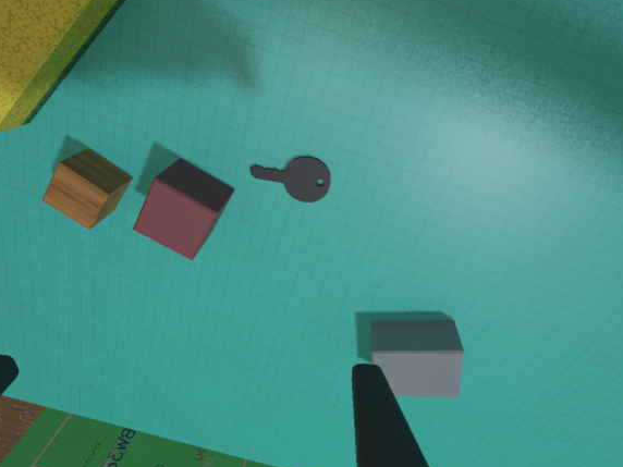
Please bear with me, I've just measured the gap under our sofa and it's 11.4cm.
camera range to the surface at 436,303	24.6cm
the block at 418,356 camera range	23cm
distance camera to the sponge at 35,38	17cm
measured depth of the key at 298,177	21.3cm
